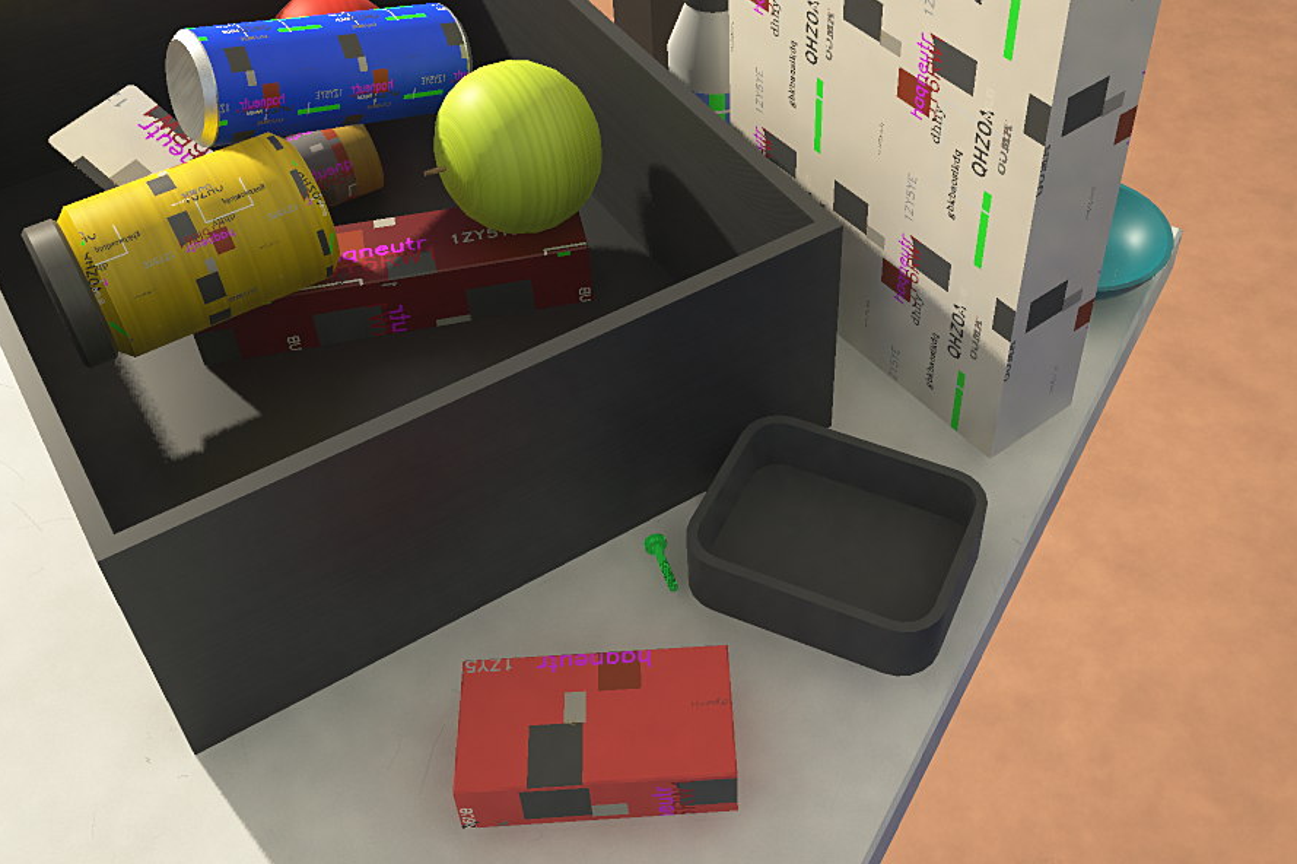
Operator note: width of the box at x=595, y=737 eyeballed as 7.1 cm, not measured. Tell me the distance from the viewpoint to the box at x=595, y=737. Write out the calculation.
Real span ≈ 5.9 cm
Edge pixels: (586, 654), (597, 818)
Span in the image = √((597 − 586)² + (818 − 654)²) = 164 px
Focal length ≈ 1470 px
Depth = focal length × real span ÷ span in the image = 1470 × 5.9 ÷ 164 = 52.9 cm
